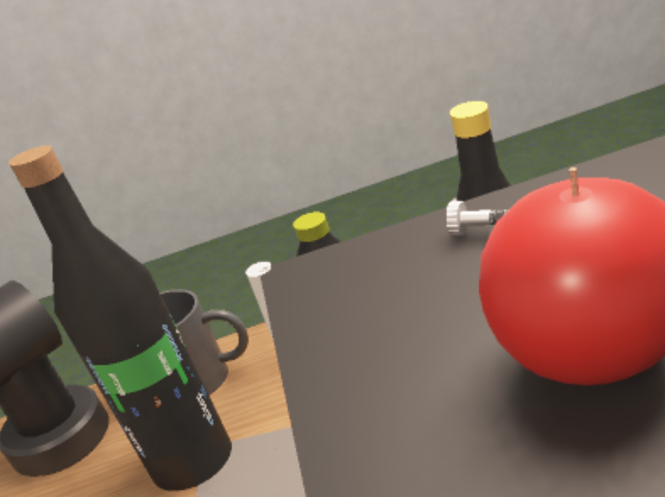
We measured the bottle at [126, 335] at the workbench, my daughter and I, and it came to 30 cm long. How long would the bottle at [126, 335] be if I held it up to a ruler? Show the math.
Physical size ~ 30.0 cm (given)
So the length is 30.0 cm.
